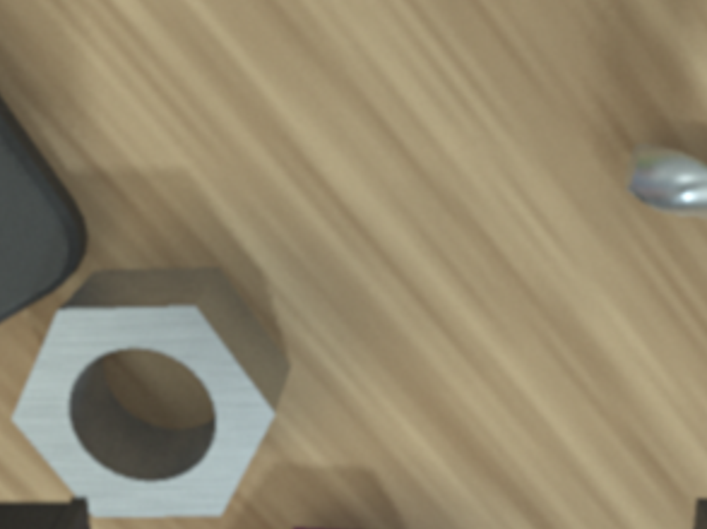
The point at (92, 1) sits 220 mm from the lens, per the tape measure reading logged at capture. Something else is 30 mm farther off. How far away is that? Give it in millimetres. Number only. 250
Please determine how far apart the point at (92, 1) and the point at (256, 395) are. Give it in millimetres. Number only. 78
